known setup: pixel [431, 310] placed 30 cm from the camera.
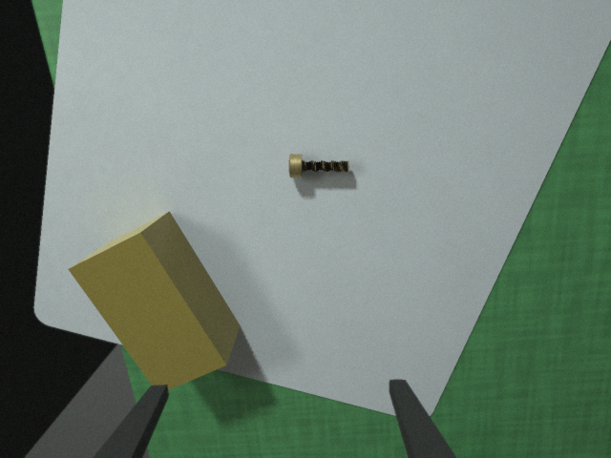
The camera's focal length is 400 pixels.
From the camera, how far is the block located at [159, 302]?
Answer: about 24.9 cm
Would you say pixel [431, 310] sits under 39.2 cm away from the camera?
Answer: yes
